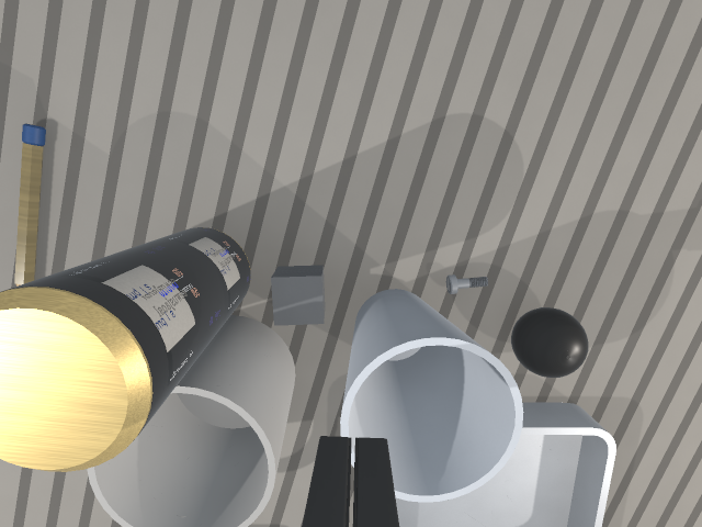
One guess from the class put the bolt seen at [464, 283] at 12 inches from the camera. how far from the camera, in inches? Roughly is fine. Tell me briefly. 9 inches or so.
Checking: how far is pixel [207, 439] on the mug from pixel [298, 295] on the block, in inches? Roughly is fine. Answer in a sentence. It comes to 4 inches.
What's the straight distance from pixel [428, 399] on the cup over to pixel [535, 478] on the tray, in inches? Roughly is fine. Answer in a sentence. That's roughly 5 inches.
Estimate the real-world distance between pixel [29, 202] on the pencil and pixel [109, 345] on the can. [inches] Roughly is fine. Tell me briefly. Close to 7 inches.
